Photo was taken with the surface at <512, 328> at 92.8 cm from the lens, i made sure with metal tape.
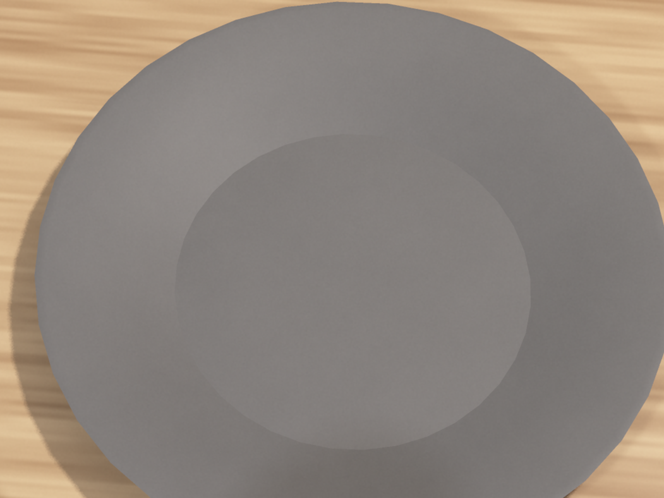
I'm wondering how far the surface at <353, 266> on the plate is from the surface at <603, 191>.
11.9 cm.
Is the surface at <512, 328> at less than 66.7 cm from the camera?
No.
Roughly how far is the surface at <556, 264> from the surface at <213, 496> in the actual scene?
19.3 cm.
